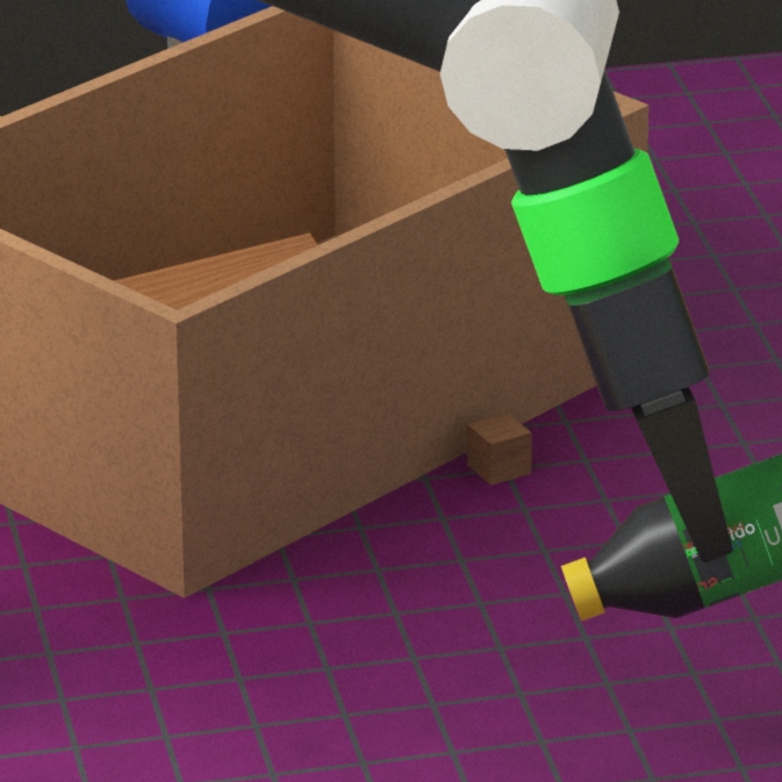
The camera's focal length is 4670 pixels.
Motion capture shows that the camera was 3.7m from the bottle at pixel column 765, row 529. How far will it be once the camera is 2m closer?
That would be 1.7m.

